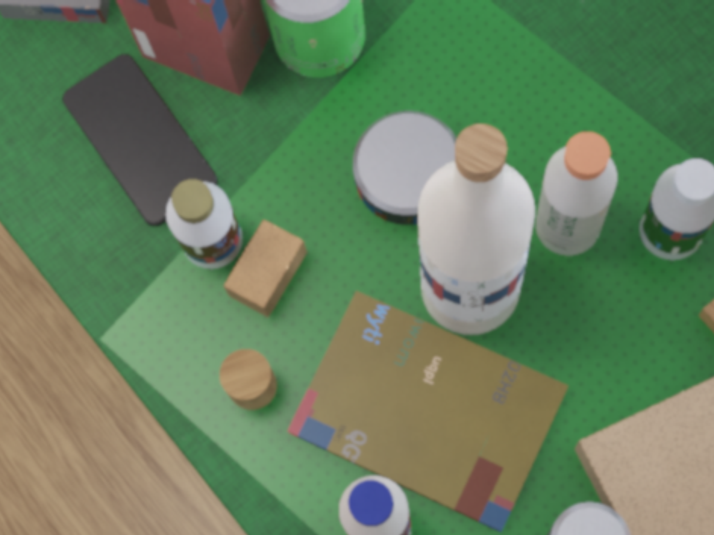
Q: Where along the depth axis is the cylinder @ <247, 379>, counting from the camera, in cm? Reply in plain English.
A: The cylinder @ <247, 379> sits about 111 centimeters away.
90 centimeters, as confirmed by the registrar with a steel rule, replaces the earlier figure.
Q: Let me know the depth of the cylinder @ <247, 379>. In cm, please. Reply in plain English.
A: The stated value is 90 centimeters.
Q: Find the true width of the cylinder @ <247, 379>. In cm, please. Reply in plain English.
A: 3 centimeters wide.
